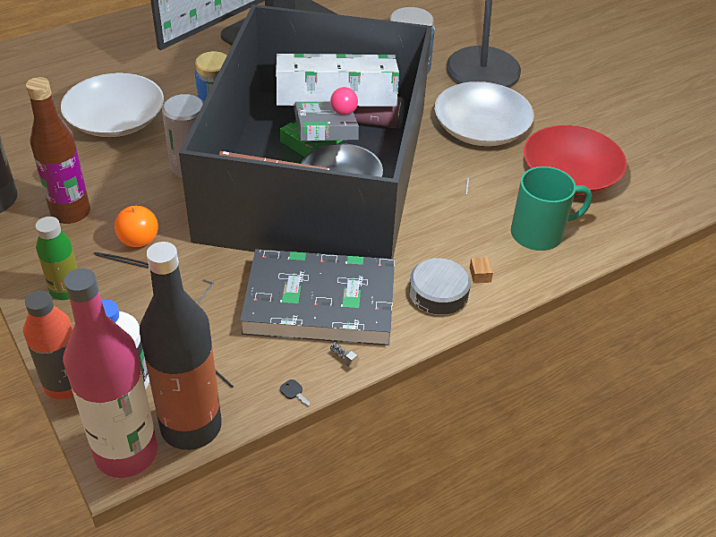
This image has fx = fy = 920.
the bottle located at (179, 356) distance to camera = 0.986 m.
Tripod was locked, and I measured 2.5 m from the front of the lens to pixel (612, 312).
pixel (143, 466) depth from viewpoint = 1.065 m.
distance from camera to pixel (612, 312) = 2.5 m.
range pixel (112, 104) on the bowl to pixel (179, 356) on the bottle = 0.736 m.
